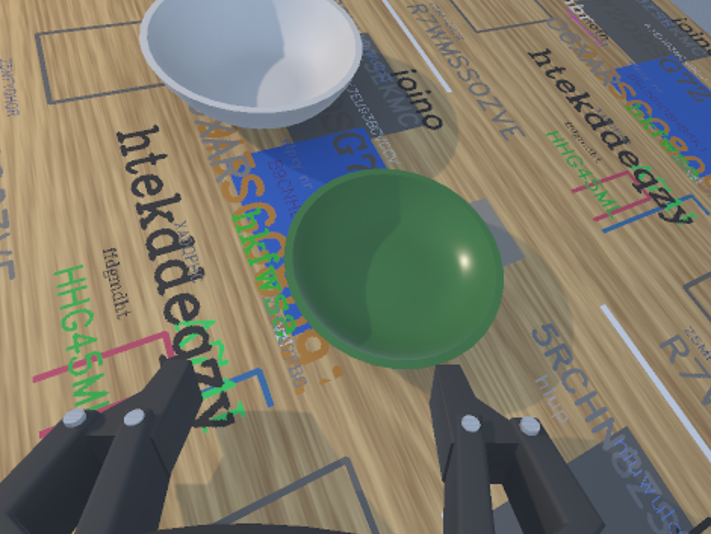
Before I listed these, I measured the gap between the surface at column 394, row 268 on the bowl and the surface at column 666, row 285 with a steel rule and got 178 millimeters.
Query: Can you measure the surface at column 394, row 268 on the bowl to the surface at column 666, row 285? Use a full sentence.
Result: Taking depth into account, the surface at column 394, row 268 on the bowl and the surface at column 666, row 285 are 178 millimeters apart.
